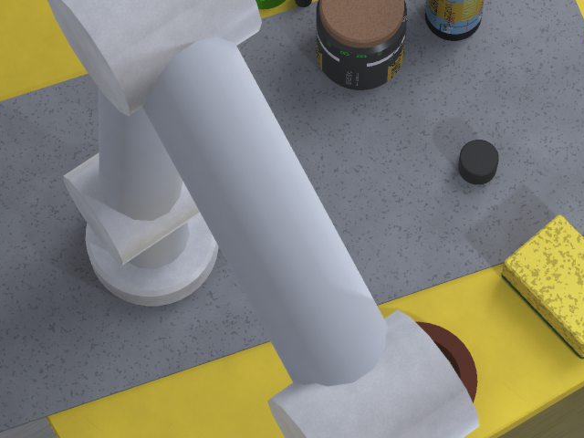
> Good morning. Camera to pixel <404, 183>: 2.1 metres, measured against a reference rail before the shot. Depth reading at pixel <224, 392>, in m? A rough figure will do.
2 metres
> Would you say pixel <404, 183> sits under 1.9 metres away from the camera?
no
